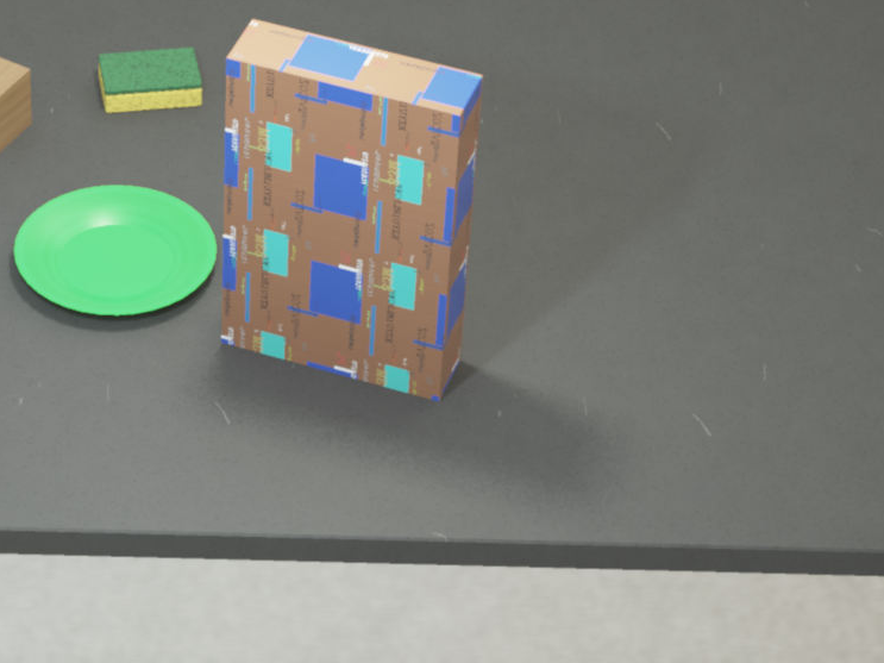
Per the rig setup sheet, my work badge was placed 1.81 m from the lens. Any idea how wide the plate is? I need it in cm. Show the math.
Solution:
Depth ≈ 277.1 cm
Opposite edges: (14, 249), (214, 249)
Size in pixels = 214 - 14 = 200 px
Focal length ≈ 3250 px
True size = depth * size in pixels / focal length = 277.1 * 200 / 3250 = 17.1 cm
